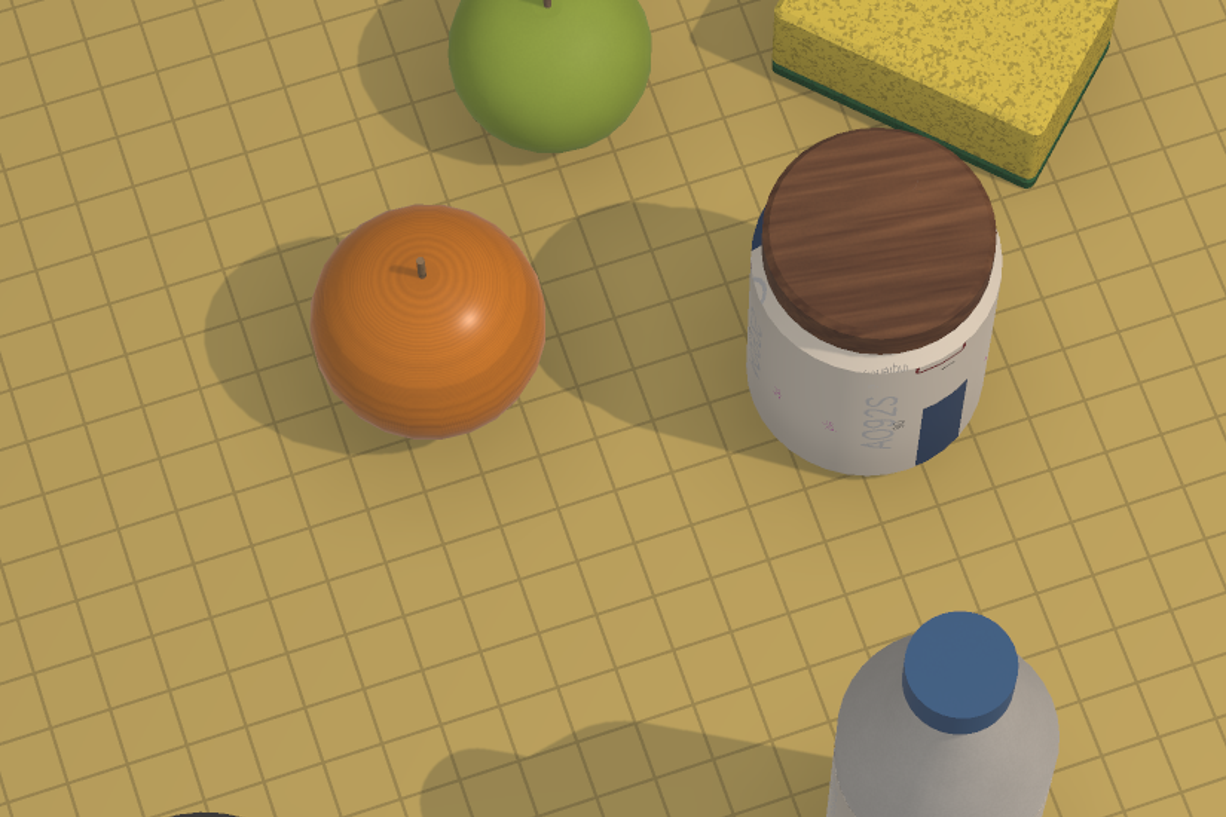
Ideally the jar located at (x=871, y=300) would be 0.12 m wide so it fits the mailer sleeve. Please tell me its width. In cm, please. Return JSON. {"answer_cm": 7.3}
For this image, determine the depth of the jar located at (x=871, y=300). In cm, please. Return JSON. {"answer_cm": 120.8}
